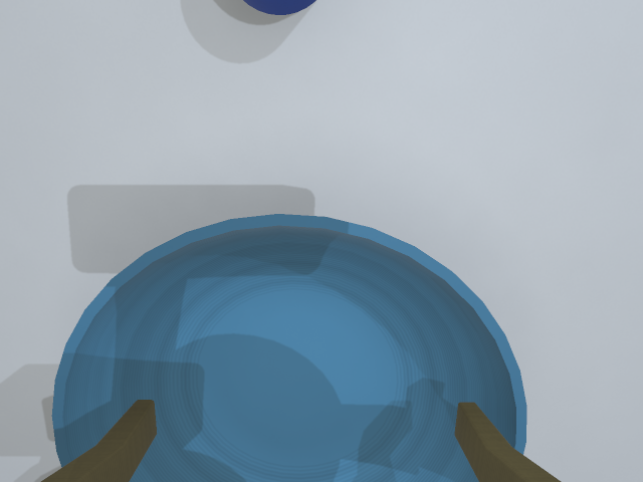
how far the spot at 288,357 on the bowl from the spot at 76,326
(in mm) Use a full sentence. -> The Euclidean distance from the spot at 288,357 on the bowl to the spot at 76,326 measures 68 mm.
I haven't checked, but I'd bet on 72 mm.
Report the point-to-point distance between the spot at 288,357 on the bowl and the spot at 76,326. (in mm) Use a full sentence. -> The 3D distance between the spot at 288,357 on the bowl and the spot at 76,326 comes to 68 mm.
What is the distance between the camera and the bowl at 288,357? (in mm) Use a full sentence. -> Relative to the camera, the bowl at 288,357 sits at a depth of 133 mm.
